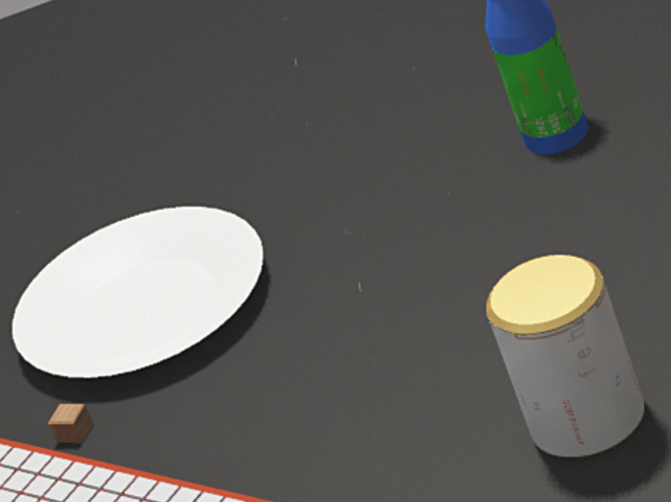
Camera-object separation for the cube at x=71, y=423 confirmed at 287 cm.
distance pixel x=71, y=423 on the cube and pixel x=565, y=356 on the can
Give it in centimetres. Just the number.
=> 53
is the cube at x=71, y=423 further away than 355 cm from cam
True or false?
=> False
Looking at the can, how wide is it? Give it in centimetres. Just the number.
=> 10
